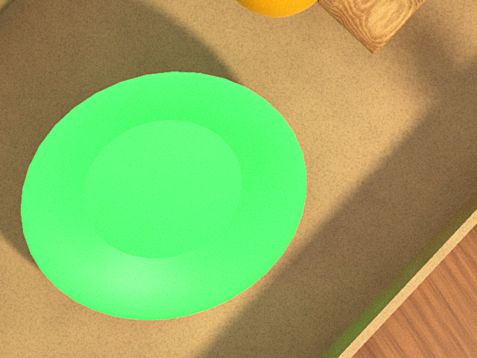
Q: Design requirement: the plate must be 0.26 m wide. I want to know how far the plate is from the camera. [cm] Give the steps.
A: Actual size ~ 16.7 cm
Edges: (32, 255), (294, 136)
Size in pixels = sqrt((294 - 32)**2 + (255 - 136)**2) = 288 px
Focal length ~ 1320 px
Distance from the camera = focal length * actual size / size in pixels = 1320 * 16.7 / 288 = 76.5 cm
